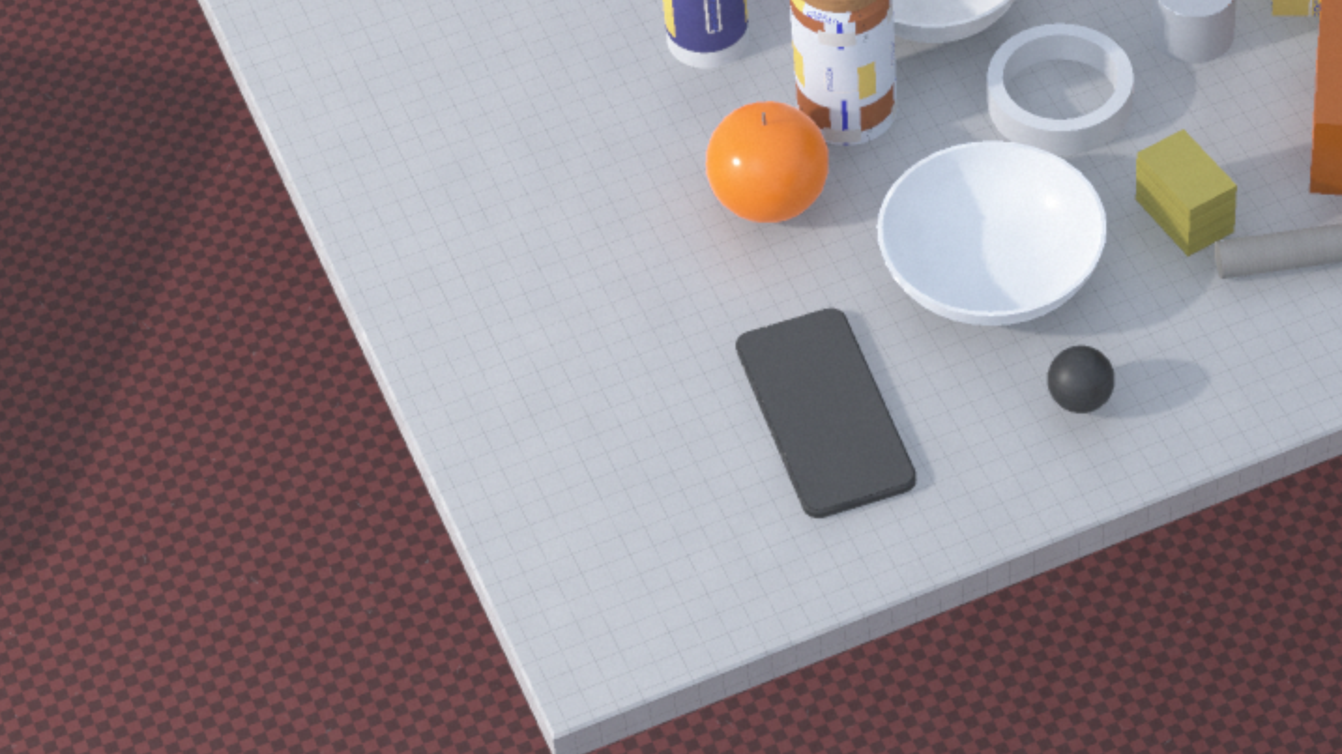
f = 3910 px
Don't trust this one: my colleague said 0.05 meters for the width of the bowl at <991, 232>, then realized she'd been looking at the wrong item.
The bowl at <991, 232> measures 0.14 meters across.
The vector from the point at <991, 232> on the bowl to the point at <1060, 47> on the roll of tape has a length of 0.16 meters.
